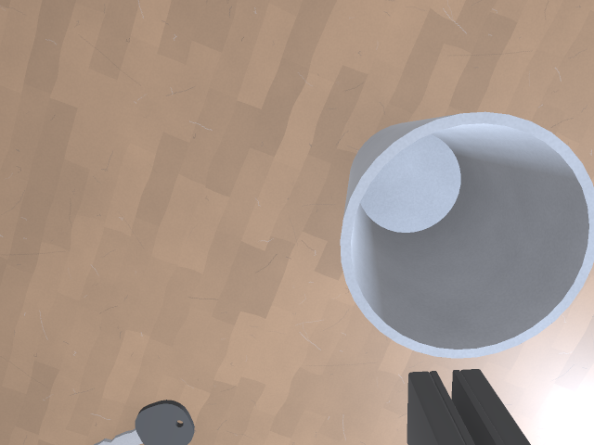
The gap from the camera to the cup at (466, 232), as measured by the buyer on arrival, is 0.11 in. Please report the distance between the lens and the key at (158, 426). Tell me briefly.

Maybe 10.4 in.

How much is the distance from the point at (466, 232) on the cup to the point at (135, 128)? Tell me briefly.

5.7 in

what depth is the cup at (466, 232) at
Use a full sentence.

Roughly 8.4 in. The 0.11 in figure must have the wrong number or unit.

